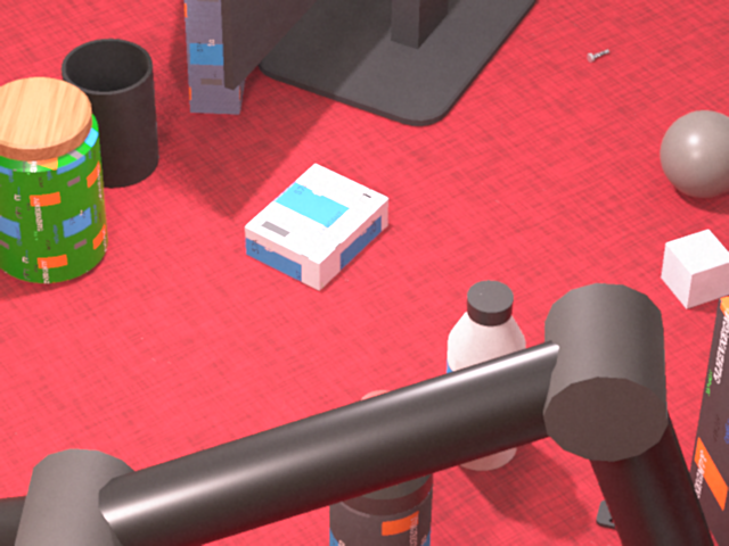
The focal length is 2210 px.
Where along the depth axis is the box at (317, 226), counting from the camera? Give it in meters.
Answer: Depth: 1.63 metres.
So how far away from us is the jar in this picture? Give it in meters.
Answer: Maybe 1.55 metres.
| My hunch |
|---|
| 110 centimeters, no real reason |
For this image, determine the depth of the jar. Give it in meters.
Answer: It's roughly 1.55 metres from the lens.
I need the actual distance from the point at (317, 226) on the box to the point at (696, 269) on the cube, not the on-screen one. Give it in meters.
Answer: Around 0.28 metres.
